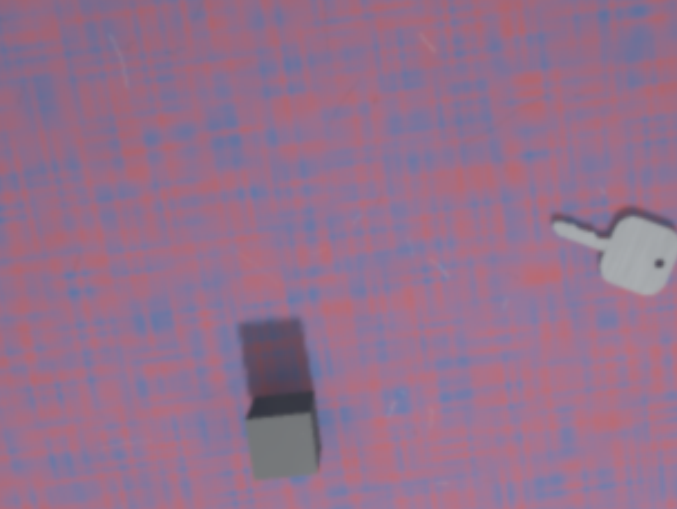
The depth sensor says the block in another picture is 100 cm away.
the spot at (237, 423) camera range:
30.8 cm
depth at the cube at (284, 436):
28.2 cm
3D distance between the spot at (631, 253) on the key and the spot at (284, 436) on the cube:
15.3 cm
